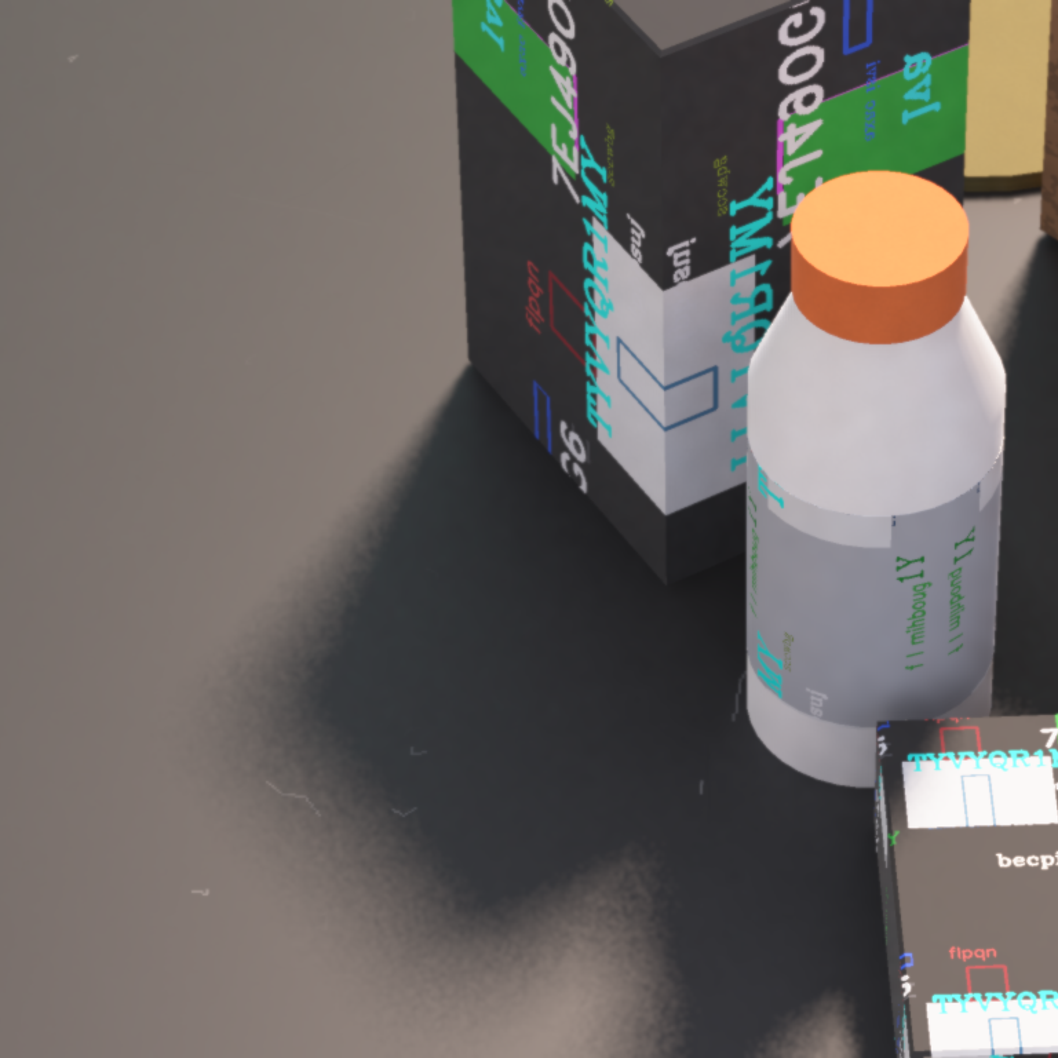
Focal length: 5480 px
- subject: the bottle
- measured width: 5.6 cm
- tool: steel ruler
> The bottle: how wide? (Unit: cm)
5.6 cm
